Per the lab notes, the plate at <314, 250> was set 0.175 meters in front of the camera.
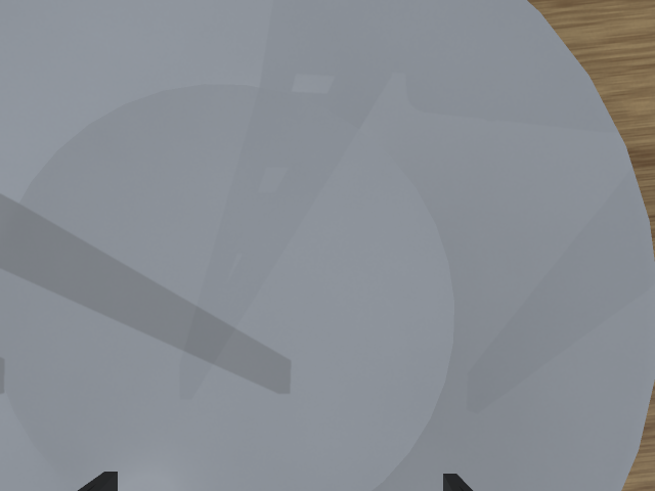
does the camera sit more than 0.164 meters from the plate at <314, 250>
yes
